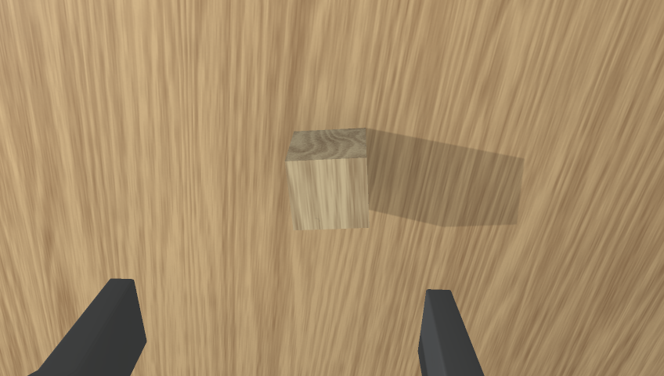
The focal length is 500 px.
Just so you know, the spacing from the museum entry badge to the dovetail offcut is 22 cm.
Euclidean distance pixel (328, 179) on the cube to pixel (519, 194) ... 7.9 cm.
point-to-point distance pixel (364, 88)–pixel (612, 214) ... 11 cm.
